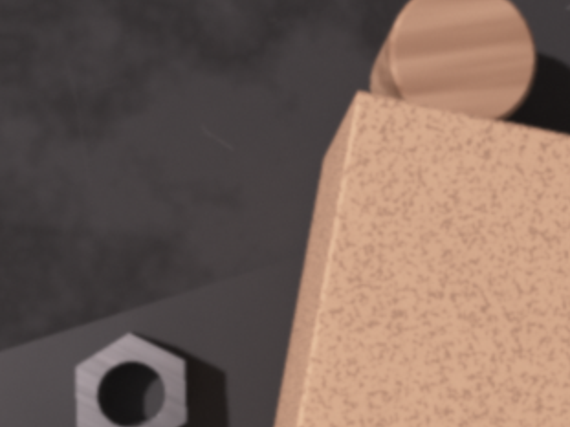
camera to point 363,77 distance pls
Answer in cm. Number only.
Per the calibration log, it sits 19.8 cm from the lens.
19.8
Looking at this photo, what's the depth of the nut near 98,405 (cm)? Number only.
17.7
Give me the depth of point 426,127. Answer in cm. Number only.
13.6
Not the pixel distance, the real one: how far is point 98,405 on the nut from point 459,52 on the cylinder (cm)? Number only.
9.1
